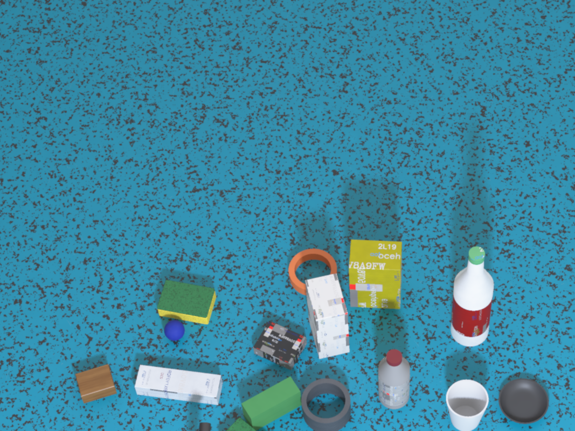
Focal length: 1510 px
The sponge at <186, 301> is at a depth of 10 feet.
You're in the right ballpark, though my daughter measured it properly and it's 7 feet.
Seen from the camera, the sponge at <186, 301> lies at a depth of 7 feet.
